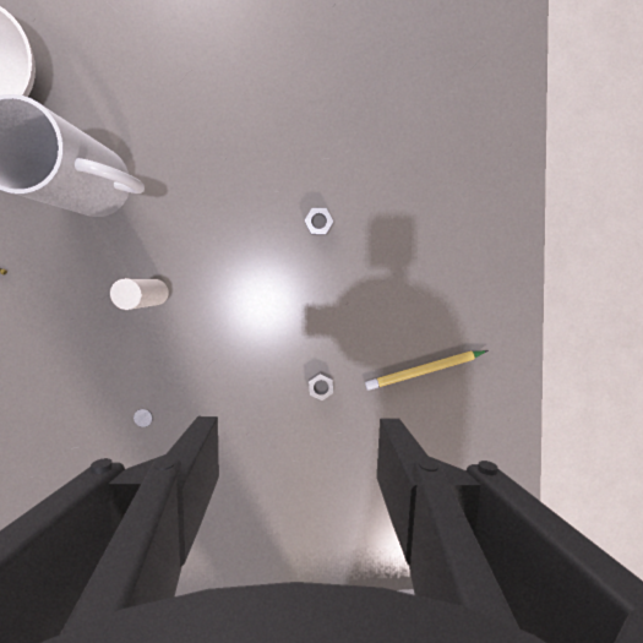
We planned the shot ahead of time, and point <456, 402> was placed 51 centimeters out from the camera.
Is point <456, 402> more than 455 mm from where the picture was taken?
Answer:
yes
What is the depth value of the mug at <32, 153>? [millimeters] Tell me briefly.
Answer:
The range from the camera to the mug at <32, 153> is 413 mm.
